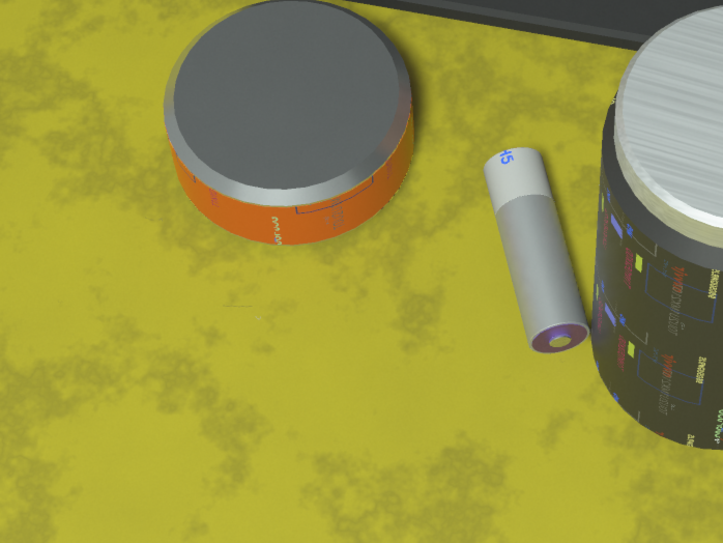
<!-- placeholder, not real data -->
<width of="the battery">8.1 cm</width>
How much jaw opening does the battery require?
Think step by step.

Distance from the camera: about 78.8 cm
Endpoints: (507, 257), (565, 242)
Size in the image = sqrt((565 - 507)^2 + (257 - 242)^2) = 60 px
Focal length: about 2350 px
Real size = distance from the camera * size in the image / focal length = 78.8 * 60 / 2350 = 2.0 cm
